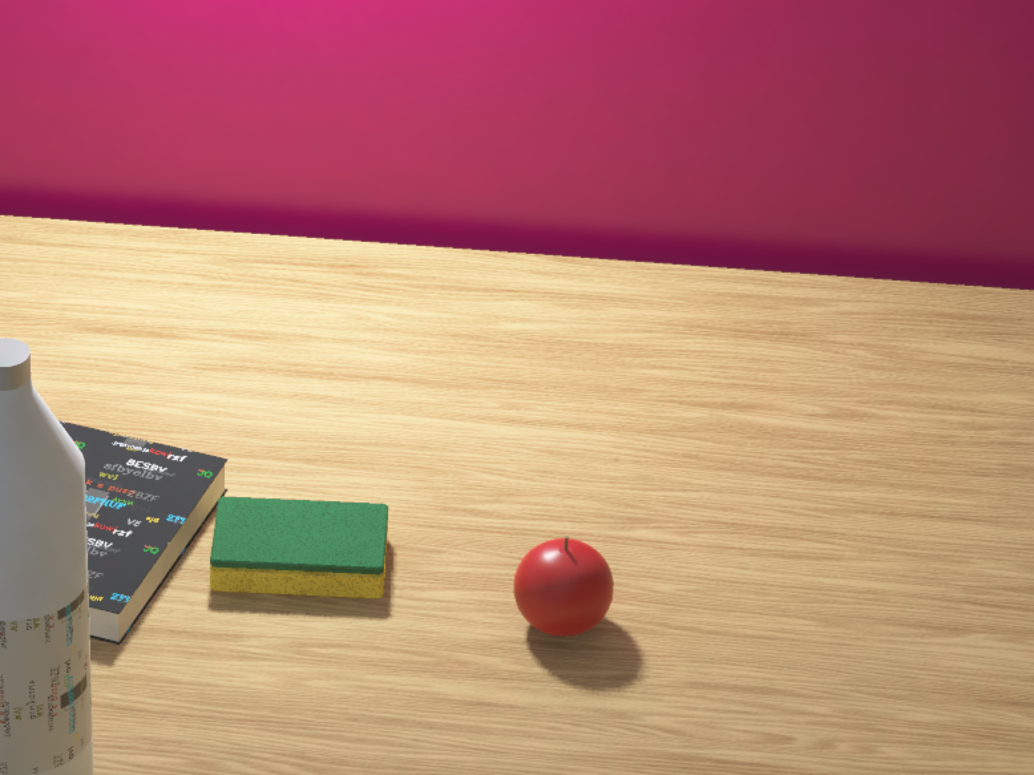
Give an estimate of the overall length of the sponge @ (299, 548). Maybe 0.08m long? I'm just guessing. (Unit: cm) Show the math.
Depth ≈ 247.3 cm
Edges: (213, 543), (386, 551)
Size in pixels = sqrt((386 - 213)^2 + (551 - 543)^2) = 173 px
Focal length ≈ 3810 px
Real size = depth * size in pixels / focal length = 247.3 * 173 / 3810 = 11.2 cm
